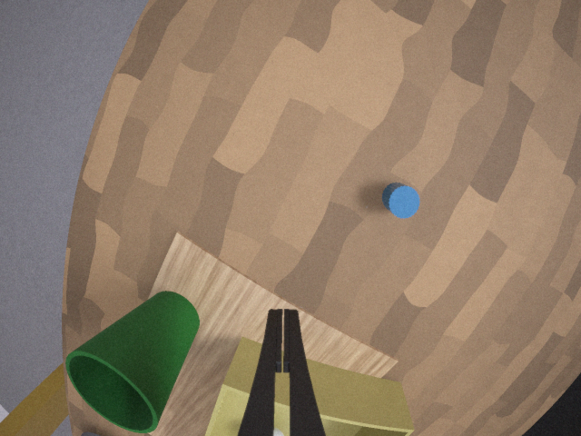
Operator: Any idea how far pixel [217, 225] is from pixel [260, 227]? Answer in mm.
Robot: 30mm
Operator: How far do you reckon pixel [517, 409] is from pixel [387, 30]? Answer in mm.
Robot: 415mm
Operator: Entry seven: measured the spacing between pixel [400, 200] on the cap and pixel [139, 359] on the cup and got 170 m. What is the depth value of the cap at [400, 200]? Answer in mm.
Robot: 162mm
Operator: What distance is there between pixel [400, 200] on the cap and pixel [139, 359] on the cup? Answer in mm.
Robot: It looks closer to 173mm, so I'd double-check that 170 m.
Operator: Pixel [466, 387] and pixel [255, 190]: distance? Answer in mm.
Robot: 267mm
